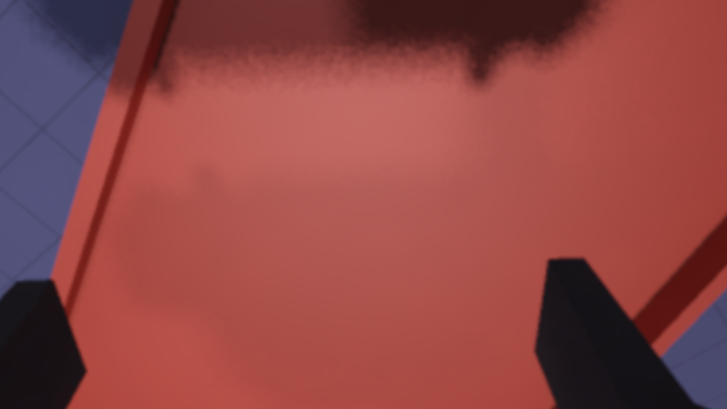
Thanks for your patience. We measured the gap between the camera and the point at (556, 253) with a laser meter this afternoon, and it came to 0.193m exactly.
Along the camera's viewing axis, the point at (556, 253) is 0.193m out.
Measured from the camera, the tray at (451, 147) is 0.177m away.
